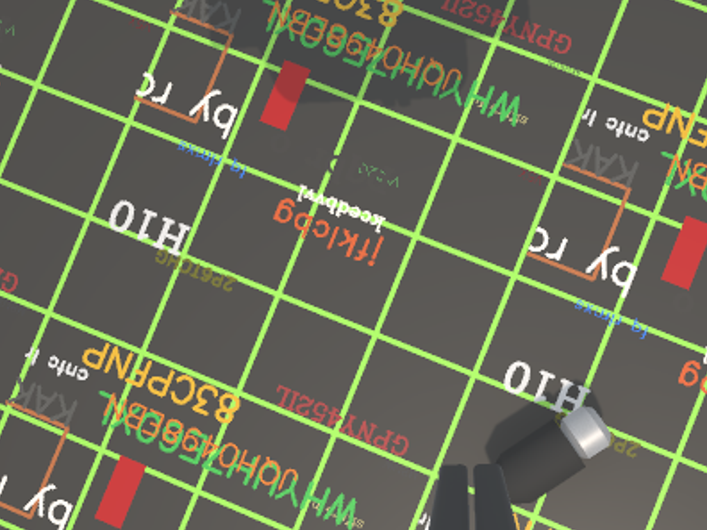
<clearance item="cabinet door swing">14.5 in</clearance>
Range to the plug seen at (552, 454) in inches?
9.7
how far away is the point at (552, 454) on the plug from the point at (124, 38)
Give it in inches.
9.1
